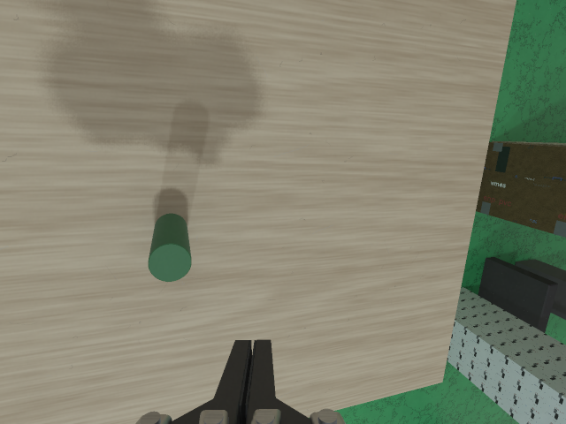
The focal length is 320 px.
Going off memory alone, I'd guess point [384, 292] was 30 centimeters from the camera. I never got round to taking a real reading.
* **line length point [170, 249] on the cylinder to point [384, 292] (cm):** 27
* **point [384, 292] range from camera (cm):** 38
